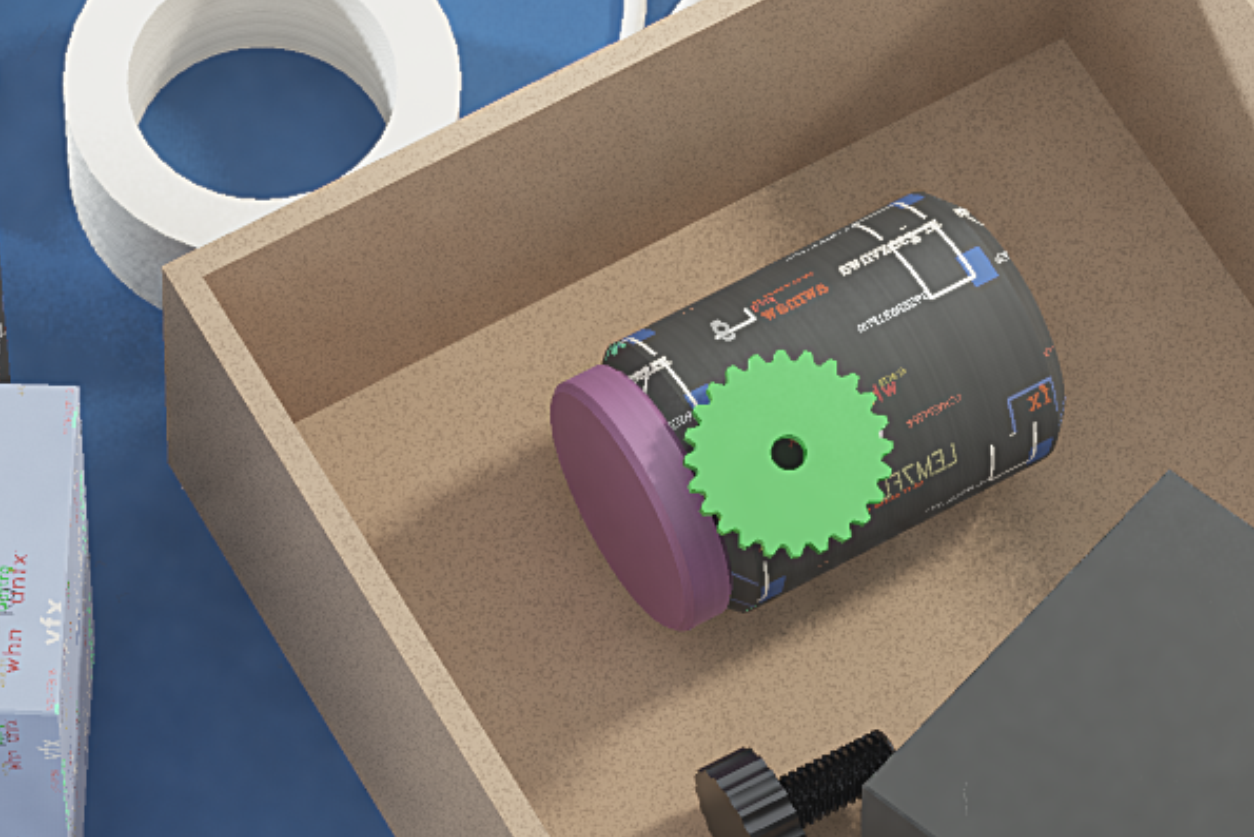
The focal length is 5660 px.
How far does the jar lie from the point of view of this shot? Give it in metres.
approximately 1.52 meters
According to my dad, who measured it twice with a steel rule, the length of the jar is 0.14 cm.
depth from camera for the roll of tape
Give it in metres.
approximately 1.62 meters
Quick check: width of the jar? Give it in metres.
approximately 0.08 meters
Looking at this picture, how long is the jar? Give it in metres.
That 0.14 cm doesn't fit this picture. I'd estimate 0.14 meters.
